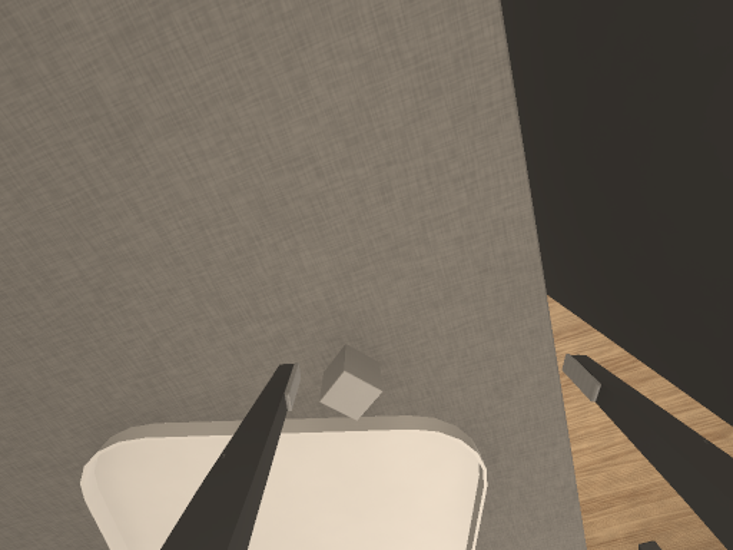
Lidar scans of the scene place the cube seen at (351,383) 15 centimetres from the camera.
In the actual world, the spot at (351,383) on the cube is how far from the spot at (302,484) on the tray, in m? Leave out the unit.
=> 0.112
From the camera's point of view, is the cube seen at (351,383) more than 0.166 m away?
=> no
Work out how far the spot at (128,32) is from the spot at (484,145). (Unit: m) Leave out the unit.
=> 0.151
